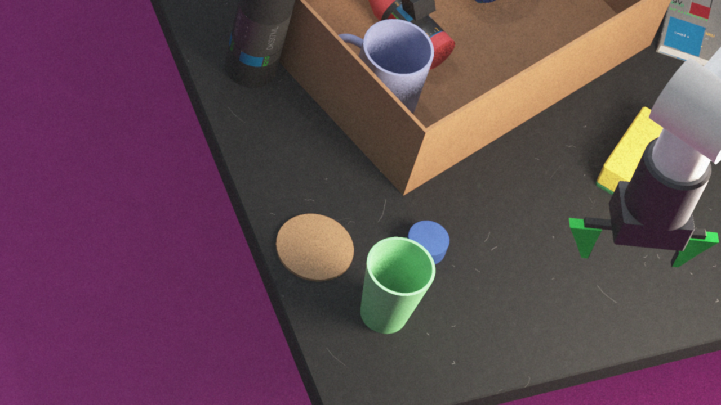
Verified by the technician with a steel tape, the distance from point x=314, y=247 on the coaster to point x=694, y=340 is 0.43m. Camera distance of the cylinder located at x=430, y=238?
2.64m
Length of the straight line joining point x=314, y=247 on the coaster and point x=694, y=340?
0.43m
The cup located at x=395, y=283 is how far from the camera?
2.6m
